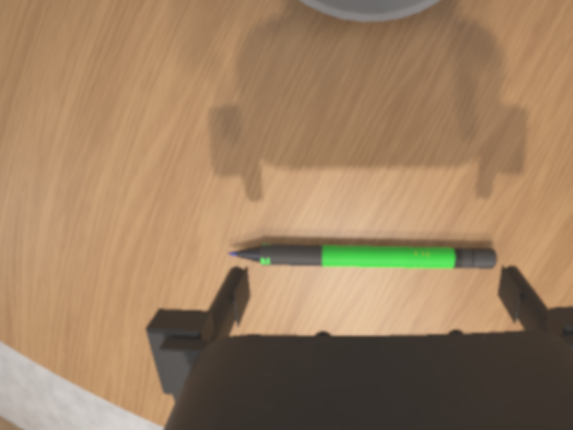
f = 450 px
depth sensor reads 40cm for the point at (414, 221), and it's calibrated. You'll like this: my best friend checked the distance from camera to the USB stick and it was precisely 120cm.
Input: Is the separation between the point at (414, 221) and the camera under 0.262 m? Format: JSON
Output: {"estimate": false}
